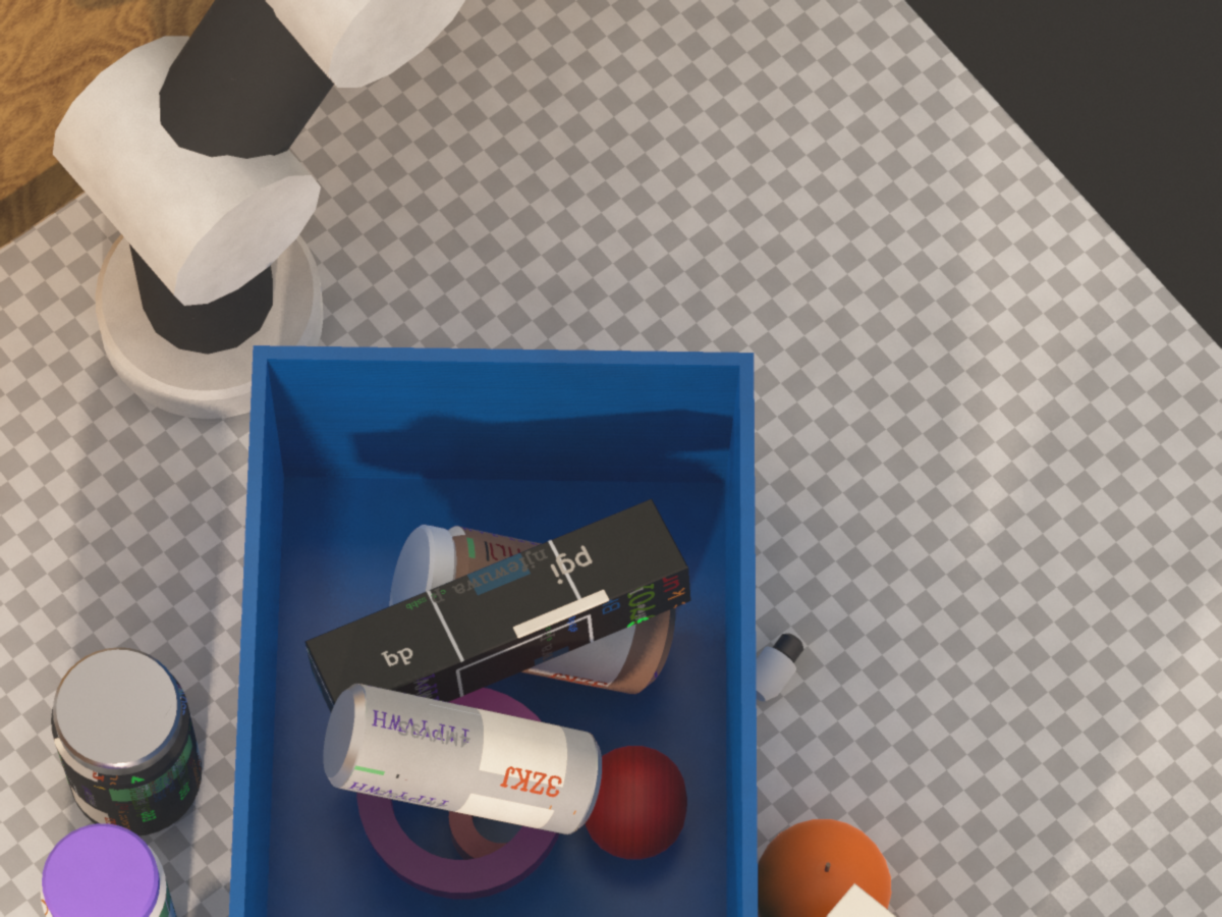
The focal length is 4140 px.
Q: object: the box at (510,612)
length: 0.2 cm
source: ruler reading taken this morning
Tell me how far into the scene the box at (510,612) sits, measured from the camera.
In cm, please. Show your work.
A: 0.2 cm can't be right, so I'll go by the picture.
Actual size ~ 19.9 cm
Endpoints: (322, 694), (678, 547)
Size in pixels = sqrt((678 - 322)**2 + (694 - 547)**2) = 385 px
Distance = focal length * actual size / size in pixels = 4140 * 19.9 / 385 = 214.0 cm
